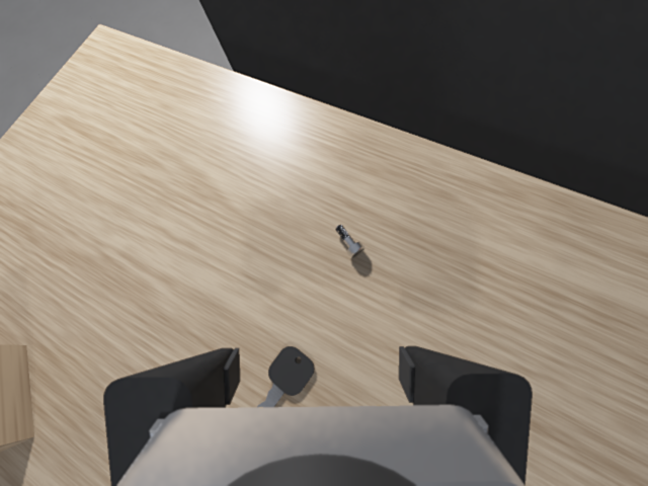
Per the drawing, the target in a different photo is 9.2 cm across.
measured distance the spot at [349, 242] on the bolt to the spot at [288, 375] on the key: 8.8 cm
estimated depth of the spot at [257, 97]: 27.1 cm
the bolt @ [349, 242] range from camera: 21.4 cm
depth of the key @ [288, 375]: 19.9 cm
